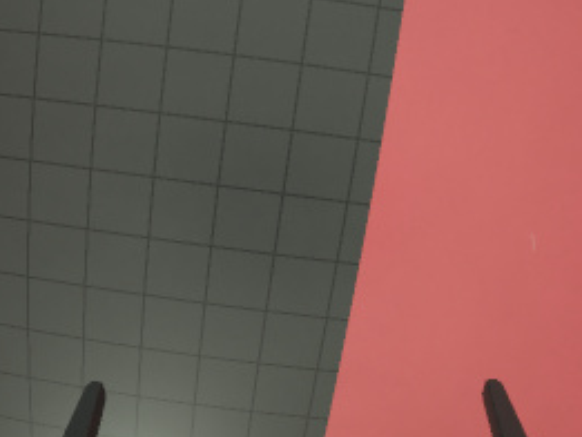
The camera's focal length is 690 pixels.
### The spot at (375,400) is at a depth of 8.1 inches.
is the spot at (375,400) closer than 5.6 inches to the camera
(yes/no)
no

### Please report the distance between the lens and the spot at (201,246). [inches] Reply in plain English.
Depth: 7.4 inches.

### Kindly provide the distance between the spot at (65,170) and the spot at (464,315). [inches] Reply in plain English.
It comes to 4.7 inches.

